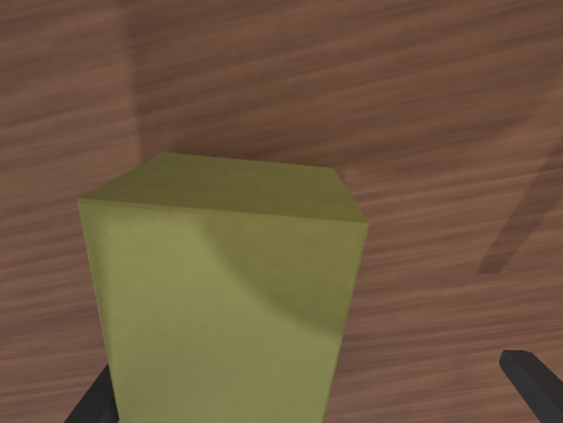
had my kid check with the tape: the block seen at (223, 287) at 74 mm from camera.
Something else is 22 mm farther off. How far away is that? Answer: That would be 96 mm.
